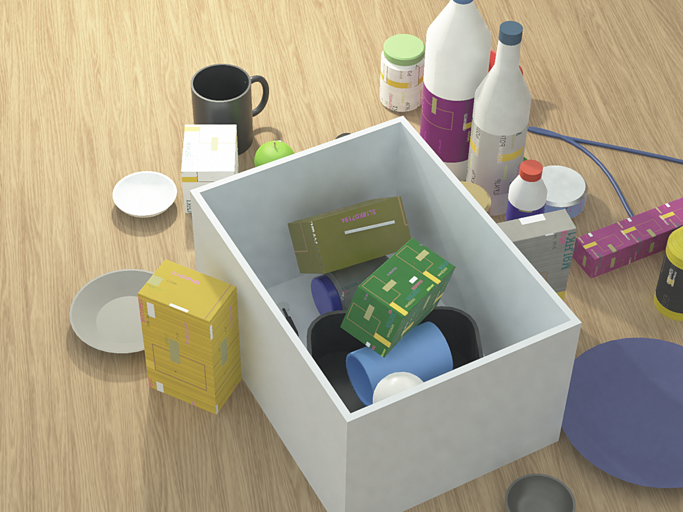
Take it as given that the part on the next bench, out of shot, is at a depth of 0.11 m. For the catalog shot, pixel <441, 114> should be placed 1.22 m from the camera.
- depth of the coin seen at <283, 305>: 1.98 m
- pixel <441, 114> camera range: 2.06 m
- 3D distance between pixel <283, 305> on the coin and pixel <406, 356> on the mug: 0.25 m
